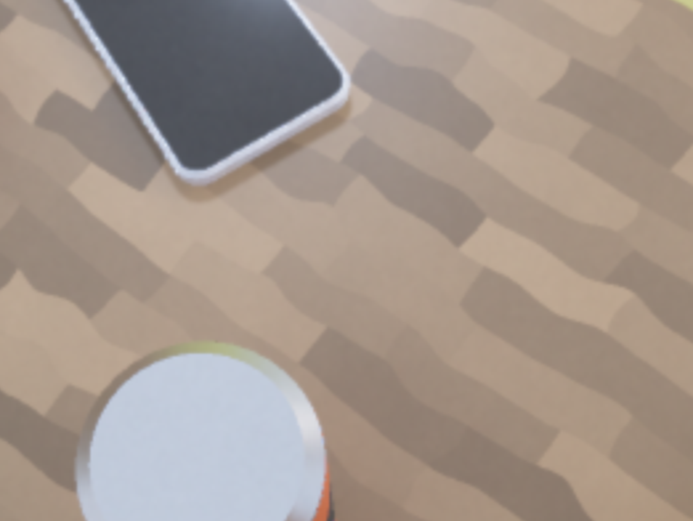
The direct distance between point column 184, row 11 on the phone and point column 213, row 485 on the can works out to 10 inches.
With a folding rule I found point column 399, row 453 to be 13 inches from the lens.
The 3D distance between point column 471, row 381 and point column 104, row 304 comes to 5 inches.
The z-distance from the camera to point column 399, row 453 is 13 inches.
